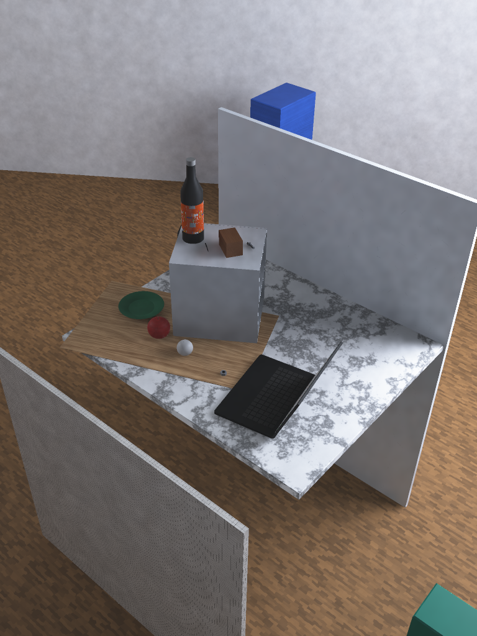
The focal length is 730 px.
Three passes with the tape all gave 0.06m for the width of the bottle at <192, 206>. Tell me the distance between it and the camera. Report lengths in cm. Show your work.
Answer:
Real size = 6.0 cm (from the question)
Edge pixels: (181, 200), (203, 200)
Size in the image = 203 − 181 = 22 px
Depth = focal length × real size / size in the image = 730 × 6.0 / 22 = 199.1 cm
